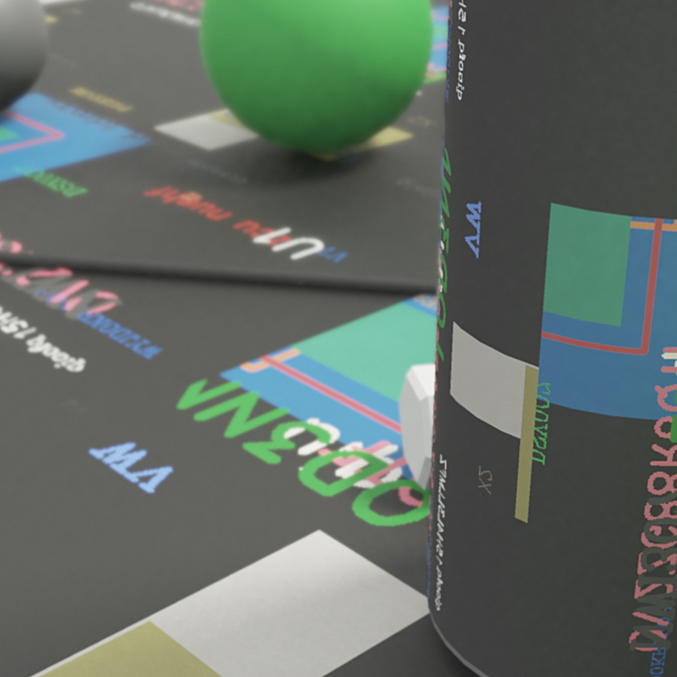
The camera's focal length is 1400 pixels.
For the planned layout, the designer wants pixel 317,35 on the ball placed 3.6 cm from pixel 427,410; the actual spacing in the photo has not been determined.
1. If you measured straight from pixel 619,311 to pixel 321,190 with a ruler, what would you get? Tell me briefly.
From pixel 619,311 to pixel 321,190 it is 22.7 cm.
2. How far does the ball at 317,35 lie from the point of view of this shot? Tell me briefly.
The camera sees the ball at 317,35 at a depth of 36.7 cm.
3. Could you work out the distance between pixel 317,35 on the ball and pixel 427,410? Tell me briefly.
The distance from pixel 317,35 on the ball to pixel 427,410 is 16.2 cm.
